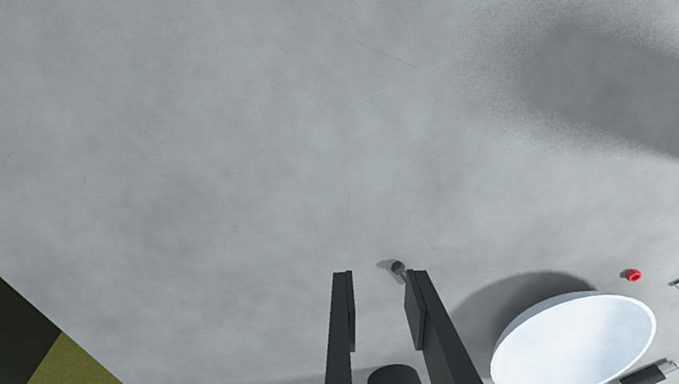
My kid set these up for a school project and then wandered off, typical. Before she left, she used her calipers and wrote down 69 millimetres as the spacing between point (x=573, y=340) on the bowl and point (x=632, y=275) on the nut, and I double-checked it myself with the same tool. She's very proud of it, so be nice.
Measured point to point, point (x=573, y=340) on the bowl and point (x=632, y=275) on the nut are 69 millimetres apart.
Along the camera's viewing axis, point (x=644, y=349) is 259 millimetres out.
